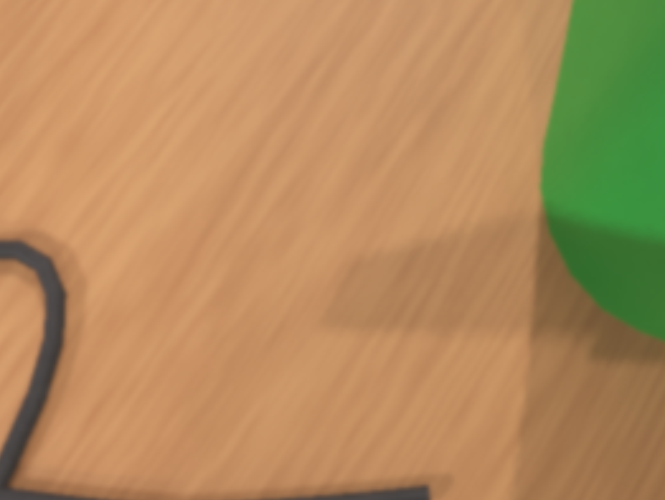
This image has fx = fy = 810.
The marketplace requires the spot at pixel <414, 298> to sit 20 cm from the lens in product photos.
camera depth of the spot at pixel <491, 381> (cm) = 19.5
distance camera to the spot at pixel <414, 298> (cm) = 19.8
